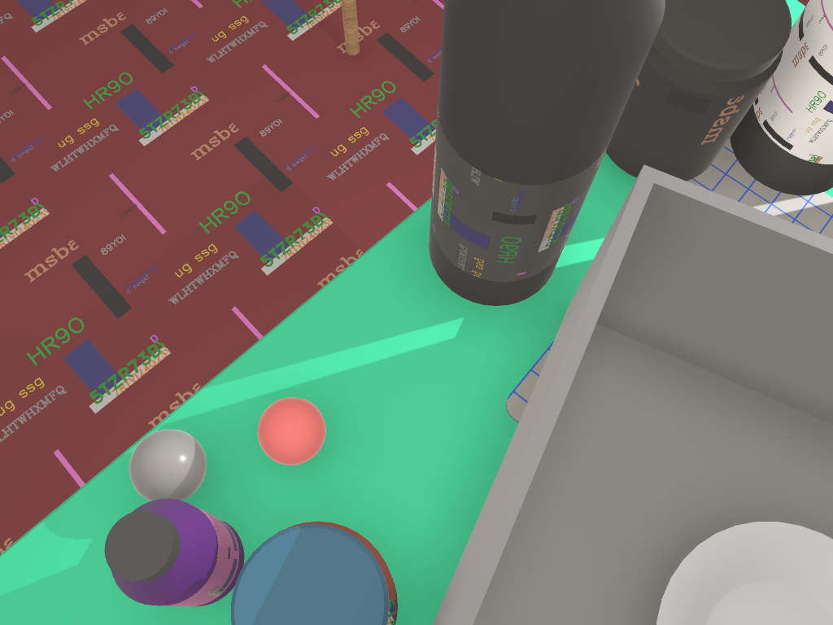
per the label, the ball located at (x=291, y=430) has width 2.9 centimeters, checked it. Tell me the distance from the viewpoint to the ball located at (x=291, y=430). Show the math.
Physical size = 2.9 cm (from the question)
Edges: (258, 431), (324, 431)
Size in pixels = 324 - 258 = 66 px
Focal length ≈ 770 px
Distance from the camera = focal length × physical size / size in pixels = 770 × 2.9 / 66 = 33.8 cm
